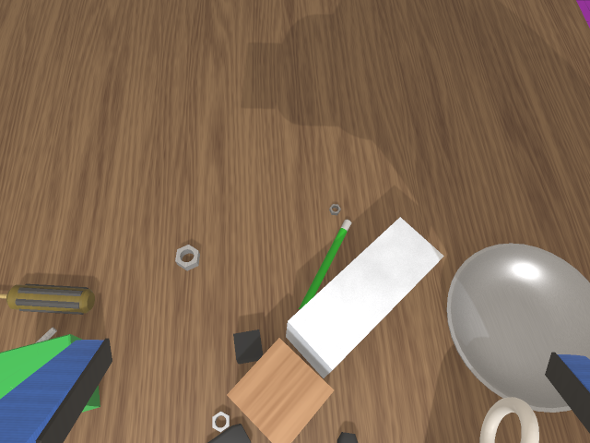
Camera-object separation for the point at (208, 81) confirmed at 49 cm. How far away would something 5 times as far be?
245 cm.

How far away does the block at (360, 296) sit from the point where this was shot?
32.6 cm.

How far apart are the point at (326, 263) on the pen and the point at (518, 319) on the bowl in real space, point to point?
17.7 cm.

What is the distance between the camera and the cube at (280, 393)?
30.3 cm.

